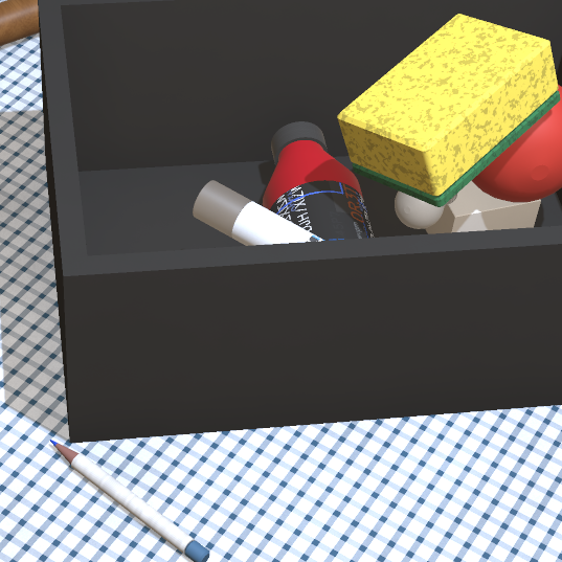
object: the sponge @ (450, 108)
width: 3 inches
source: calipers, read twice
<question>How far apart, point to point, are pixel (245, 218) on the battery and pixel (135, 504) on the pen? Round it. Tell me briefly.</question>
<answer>7 inches</answer>
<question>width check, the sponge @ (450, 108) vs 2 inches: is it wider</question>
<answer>Yes.</answer>
